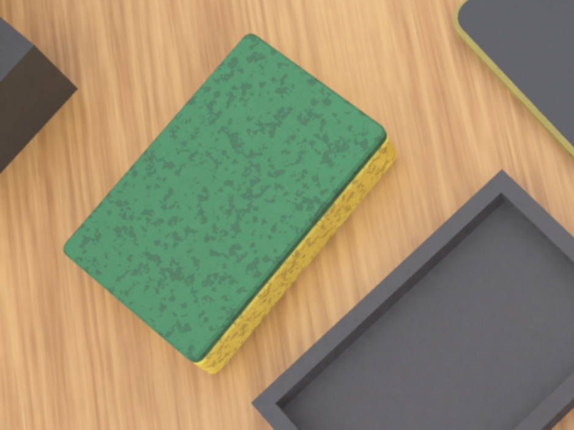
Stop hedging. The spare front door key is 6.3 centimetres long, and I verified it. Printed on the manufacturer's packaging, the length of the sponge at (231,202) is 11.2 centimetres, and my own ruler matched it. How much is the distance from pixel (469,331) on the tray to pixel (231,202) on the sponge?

10.2 centimetres.

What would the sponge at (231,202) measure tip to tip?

11.2 centimetres.

